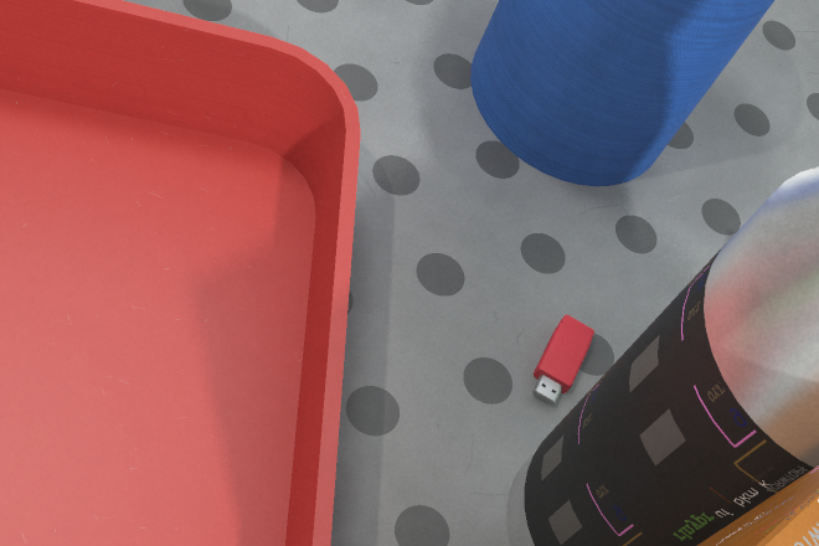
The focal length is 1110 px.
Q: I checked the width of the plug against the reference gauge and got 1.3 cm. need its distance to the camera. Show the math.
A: Physical span ≈ 1.3 cm (from the question)
Opposite edges: (543, 352), (579, 369)
Apparent span = √((579 − 543)² + (369 − 352)²) = 40 px
Depth = focal length × physical span ÷ apparent span = 1110 × 1.3 ÷ 40 = 36.1 cm
